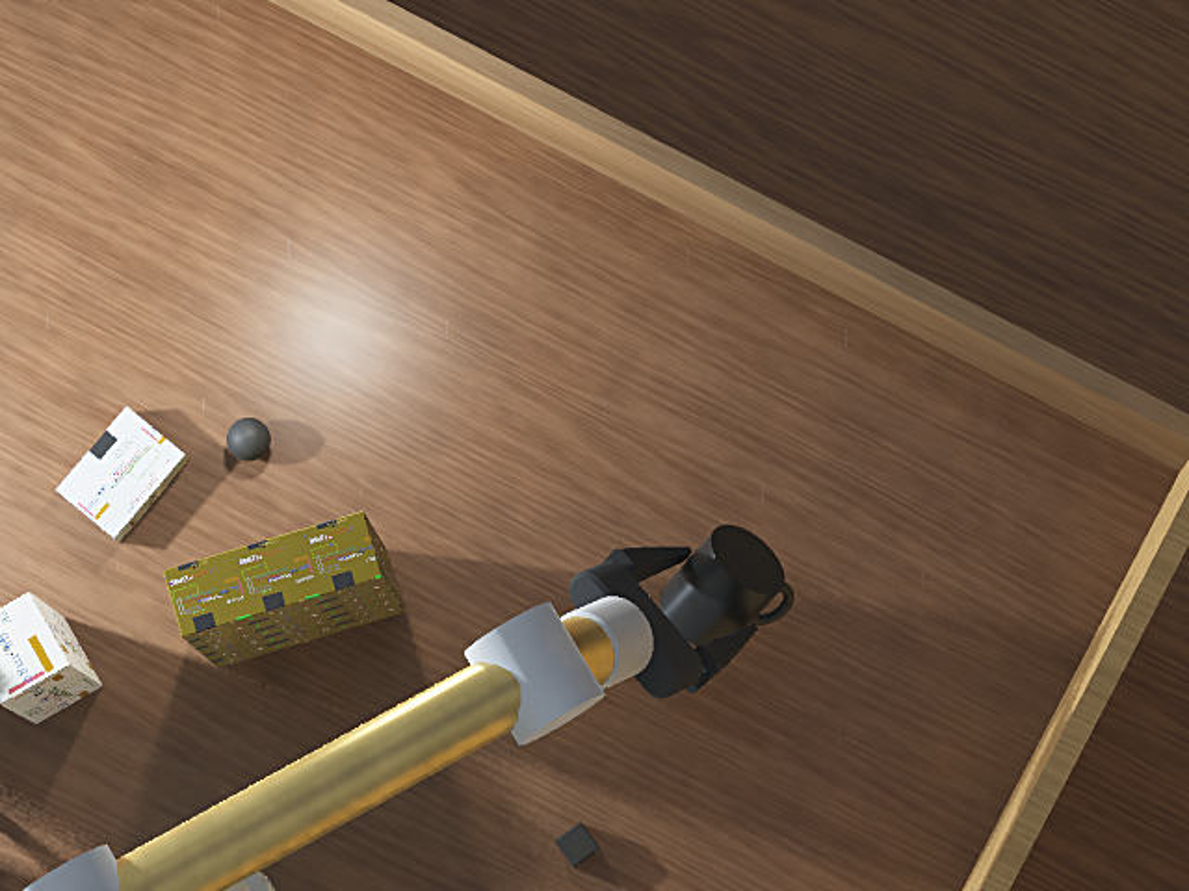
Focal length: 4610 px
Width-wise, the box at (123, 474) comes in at 0.1 metres.
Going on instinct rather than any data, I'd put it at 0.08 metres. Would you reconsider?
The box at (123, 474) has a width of 0.1 metres.
